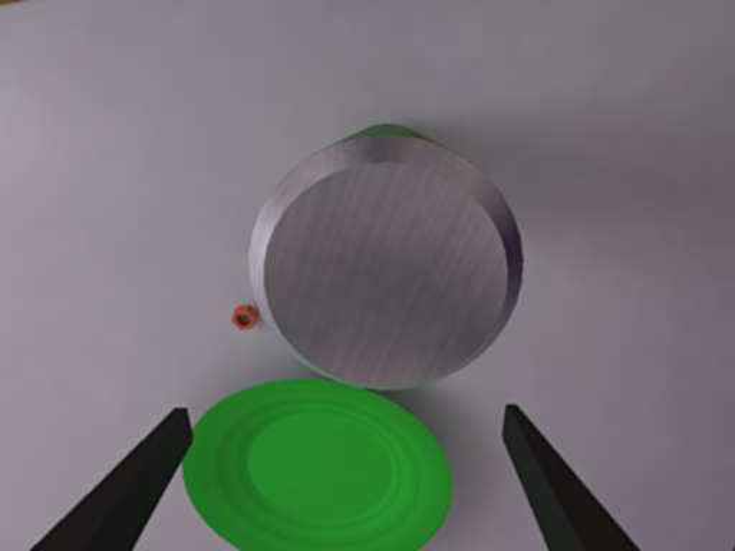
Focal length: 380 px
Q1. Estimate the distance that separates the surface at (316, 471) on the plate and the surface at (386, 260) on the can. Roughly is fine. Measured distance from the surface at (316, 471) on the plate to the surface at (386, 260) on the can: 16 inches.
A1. 16 inches

